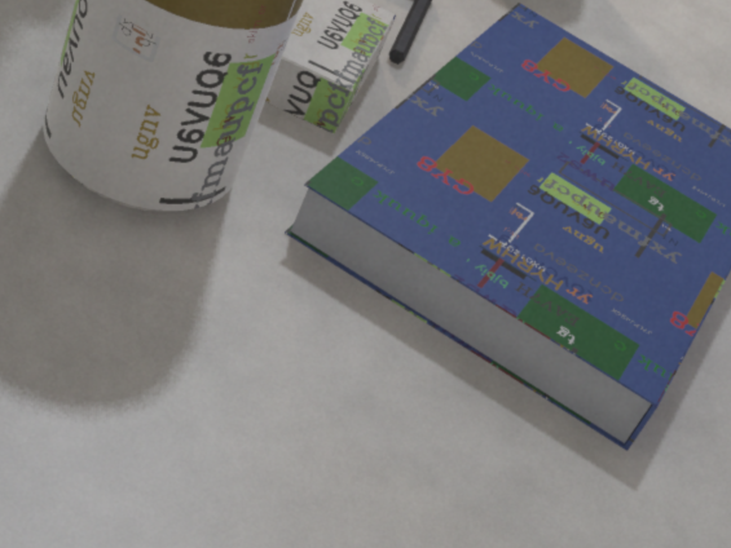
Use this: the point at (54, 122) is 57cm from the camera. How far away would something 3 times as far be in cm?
171cm
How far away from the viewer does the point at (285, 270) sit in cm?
58.1cm
